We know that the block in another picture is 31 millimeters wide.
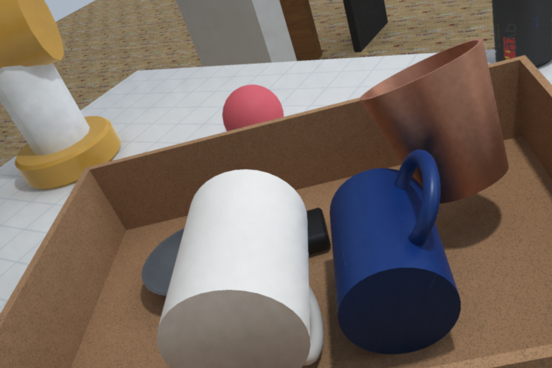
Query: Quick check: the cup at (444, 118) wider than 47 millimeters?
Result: Yes
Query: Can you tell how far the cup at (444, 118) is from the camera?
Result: 353 millimeters
